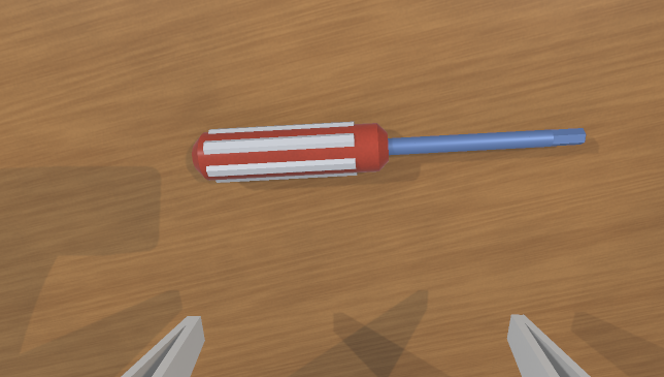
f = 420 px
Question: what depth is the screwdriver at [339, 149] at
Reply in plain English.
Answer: The screwdriver at [339, 149] is at a depth of 12.3 cm.

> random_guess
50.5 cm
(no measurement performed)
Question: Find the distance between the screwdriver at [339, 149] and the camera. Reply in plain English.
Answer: The distance between the lens and the screwdriver at [339, 149] is 12.3 cm.

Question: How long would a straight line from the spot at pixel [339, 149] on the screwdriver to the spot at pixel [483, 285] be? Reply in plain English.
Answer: The straight-line distance between the spot at pixel [339, 149] on the screwdriver and the spot at pixel [483, 285] is 7.9 cm.

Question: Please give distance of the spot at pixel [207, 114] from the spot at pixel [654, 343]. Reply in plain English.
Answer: The segment joining the spot at pixel [207, 114] and the spot at pixel [654, 343] has a length of 19.1 cm.

